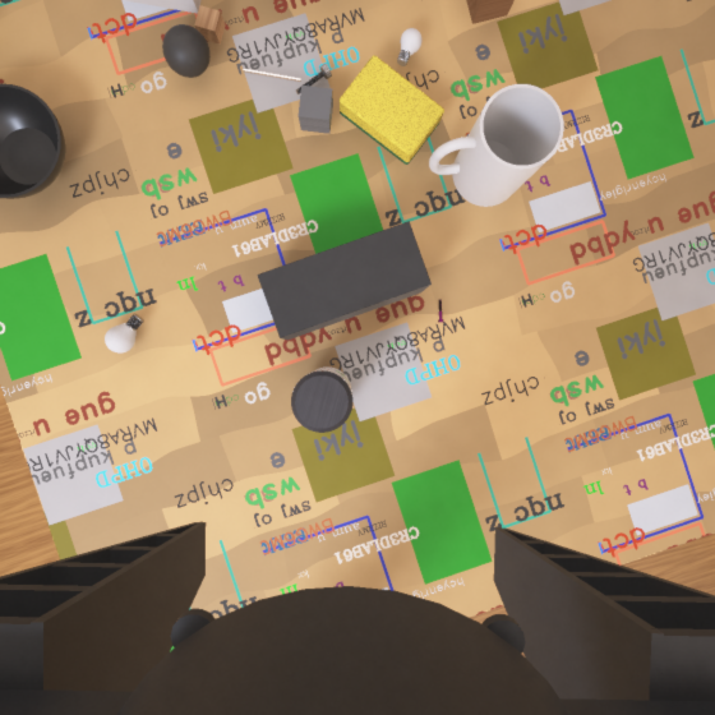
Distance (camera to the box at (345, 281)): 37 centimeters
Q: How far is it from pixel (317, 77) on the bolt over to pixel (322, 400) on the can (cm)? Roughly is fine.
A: Roughly 28 centimeters.
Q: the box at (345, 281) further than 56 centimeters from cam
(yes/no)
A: No.
